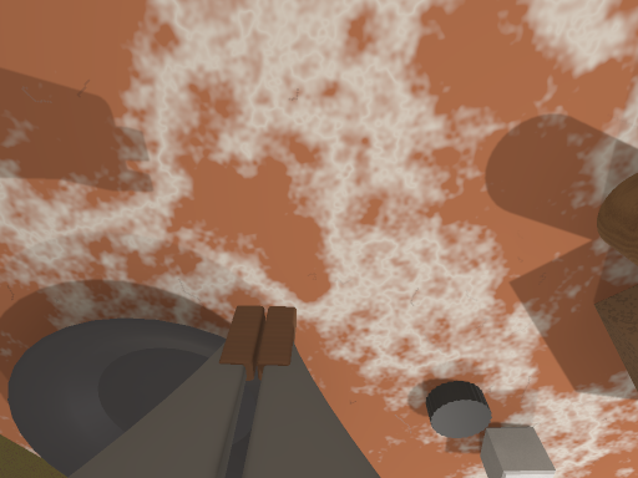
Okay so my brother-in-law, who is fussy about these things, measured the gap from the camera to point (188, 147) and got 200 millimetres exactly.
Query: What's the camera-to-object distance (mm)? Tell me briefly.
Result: According to the information above, 200 millimetres.
